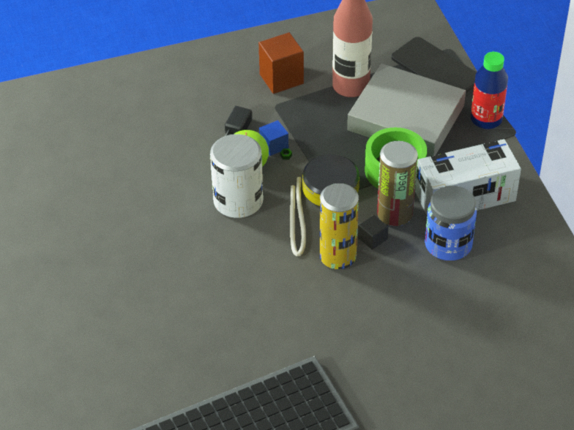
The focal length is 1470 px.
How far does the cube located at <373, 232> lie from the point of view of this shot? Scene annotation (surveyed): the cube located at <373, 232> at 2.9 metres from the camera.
2.9 metres
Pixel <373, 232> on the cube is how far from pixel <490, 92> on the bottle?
0.42 metres
